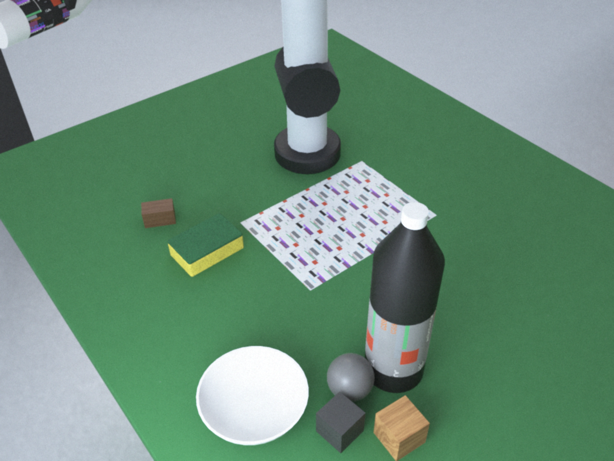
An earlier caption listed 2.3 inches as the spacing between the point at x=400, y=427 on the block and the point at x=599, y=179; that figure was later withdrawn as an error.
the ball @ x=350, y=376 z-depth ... 34.5 inches
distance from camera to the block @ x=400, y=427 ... 32.9 inches
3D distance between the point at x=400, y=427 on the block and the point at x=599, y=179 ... 71 inches
